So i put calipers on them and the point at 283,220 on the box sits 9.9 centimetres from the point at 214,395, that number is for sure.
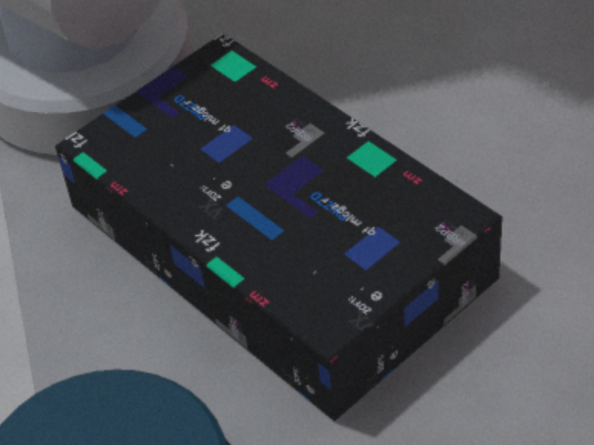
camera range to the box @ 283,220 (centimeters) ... 74.8
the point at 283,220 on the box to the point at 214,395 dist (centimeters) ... 9.9
